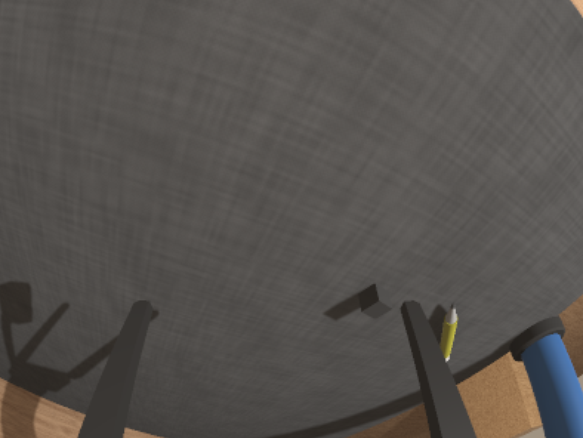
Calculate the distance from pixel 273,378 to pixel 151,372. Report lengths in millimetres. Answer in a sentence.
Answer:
They're about 174 millimetres apart.
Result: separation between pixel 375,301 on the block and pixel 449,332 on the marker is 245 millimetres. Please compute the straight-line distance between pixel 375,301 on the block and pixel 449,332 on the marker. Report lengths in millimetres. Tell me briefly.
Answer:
From what you told me, 245 millimetres.
